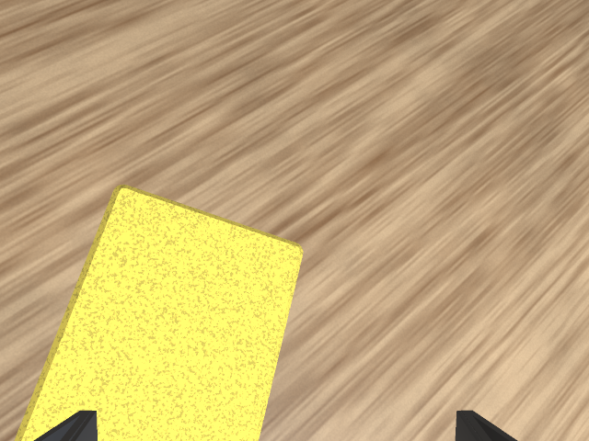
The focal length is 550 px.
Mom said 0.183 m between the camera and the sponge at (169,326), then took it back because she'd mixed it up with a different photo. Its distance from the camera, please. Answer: about 0.172 m
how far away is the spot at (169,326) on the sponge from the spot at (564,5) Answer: about 0.298 m
